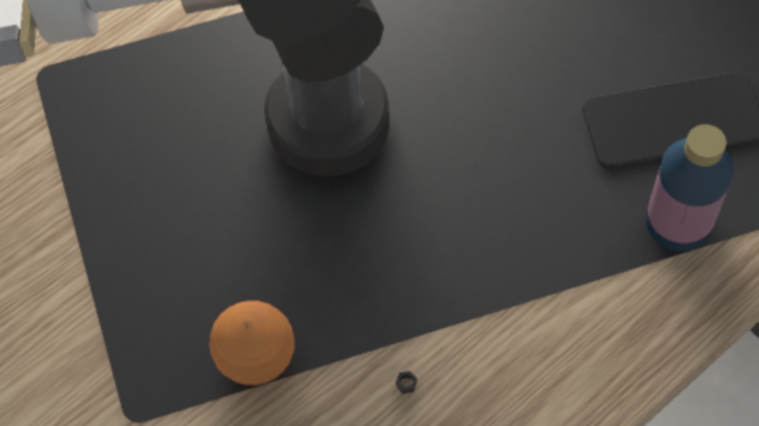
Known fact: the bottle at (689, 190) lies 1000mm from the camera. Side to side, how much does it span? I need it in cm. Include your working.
Depth = 100.0 cm, as given
Edge pixels: (659, 175), (723, 199)
Size in the image = sqrt((723 - 659)^2 + (199 - 175)^2) = 68 px
Focal length ≈ 1300 px
Physical size = depth * size in the image / focal length = 100.0 * 68 / 1300 = 5.2 cm
